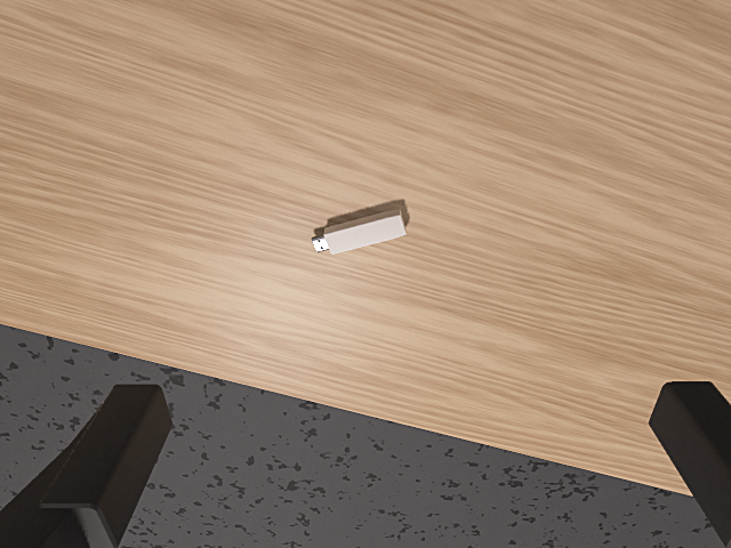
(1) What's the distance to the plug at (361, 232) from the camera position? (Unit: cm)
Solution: approximately 22.6 cm
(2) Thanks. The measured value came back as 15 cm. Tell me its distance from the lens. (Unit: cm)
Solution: 15 cm
